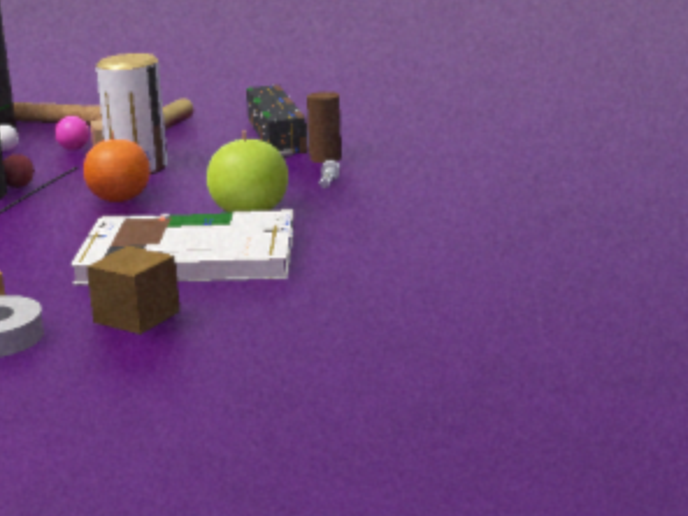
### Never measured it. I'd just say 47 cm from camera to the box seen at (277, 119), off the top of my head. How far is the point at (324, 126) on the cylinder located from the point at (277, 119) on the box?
6.3 cm

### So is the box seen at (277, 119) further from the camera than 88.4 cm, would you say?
yes

